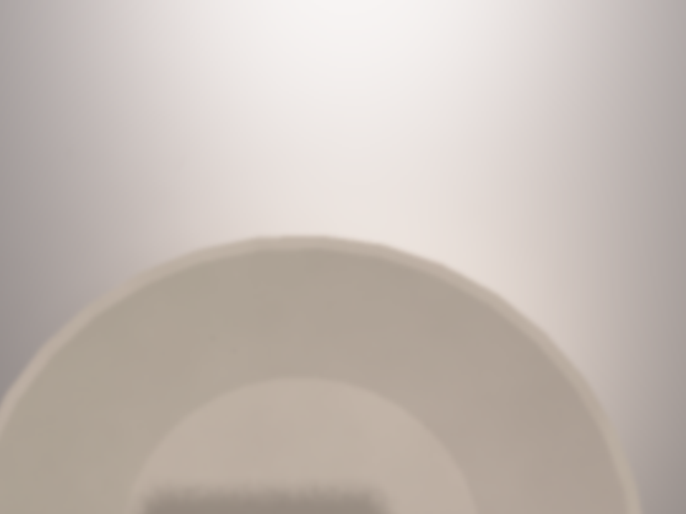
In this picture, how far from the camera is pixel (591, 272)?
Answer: Around 29 cm.
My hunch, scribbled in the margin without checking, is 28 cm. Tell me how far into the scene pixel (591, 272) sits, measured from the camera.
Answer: Roughly 29 cm.
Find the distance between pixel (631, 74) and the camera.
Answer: I'd say 29 cm.
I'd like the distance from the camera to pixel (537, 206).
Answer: It's 29 cm away.
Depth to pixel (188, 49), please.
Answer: The depth is 28 cm.
